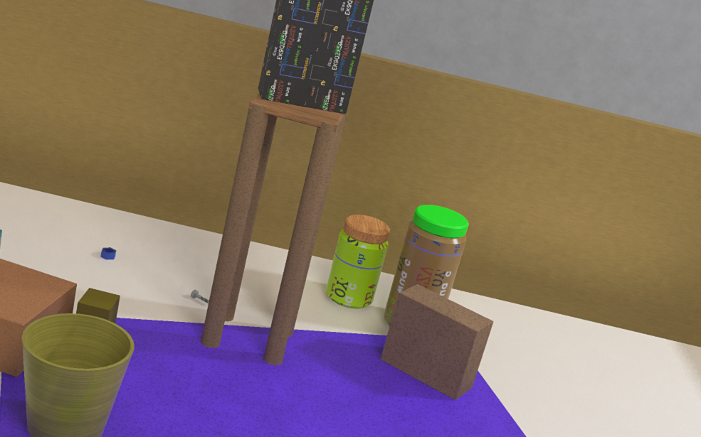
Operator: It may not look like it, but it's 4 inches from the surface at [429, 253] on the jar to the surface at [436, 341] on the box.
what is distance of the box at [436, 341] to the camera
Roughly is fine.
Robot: 36 inches
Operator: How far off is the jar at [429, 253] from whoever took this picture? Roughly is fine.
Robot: 38 inches
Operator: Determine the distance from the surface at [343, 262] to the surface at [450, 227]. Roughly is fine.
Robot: 5 inches
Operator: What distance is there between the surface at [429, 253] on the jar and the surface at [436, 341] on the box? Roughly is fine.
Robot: 4 inches
